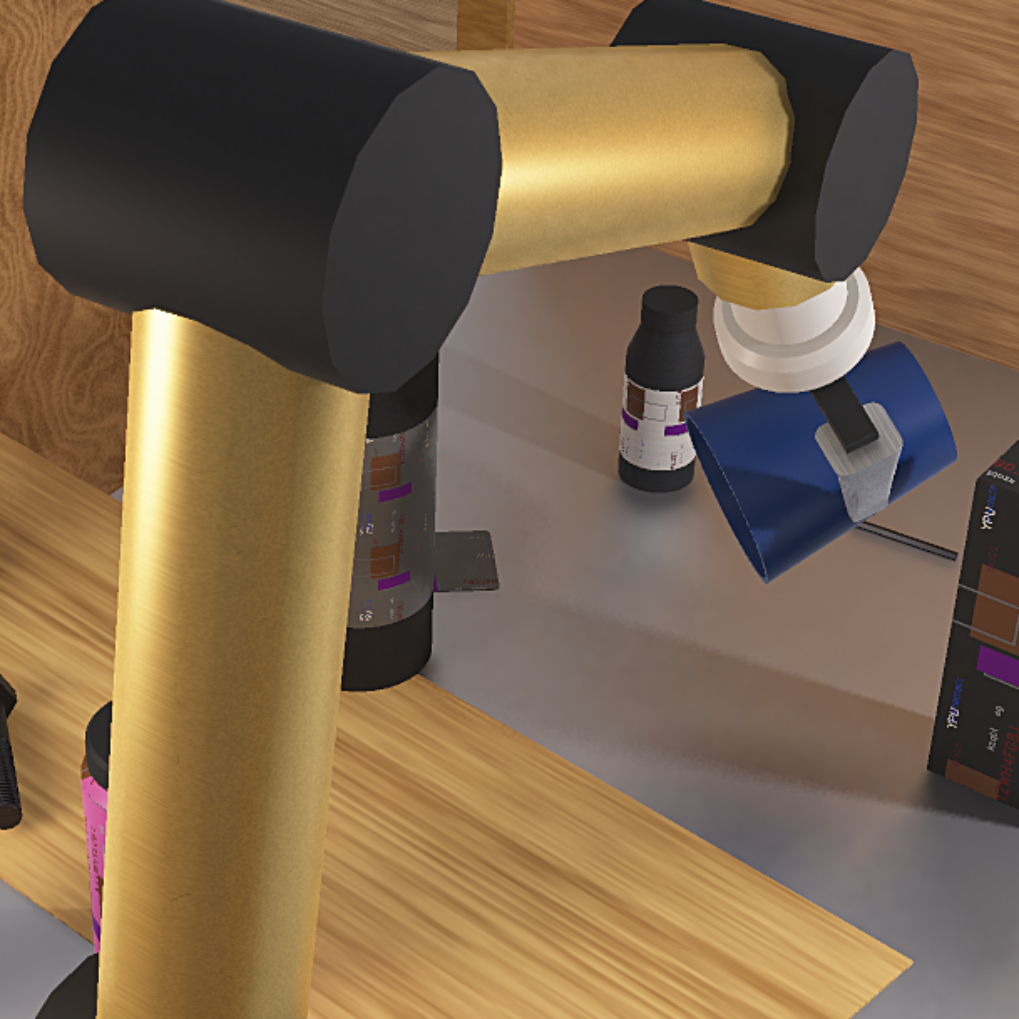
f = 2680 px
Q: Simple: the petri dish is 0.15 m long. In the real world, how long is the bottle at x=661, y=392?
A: about 0.12 m
